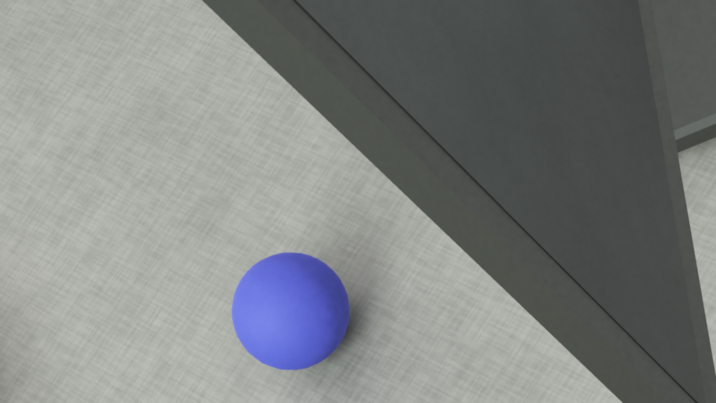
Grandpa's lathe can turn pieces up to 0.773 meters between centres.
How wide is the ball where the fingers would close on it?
0.037 meters
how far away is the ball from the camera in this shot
0.808 meters
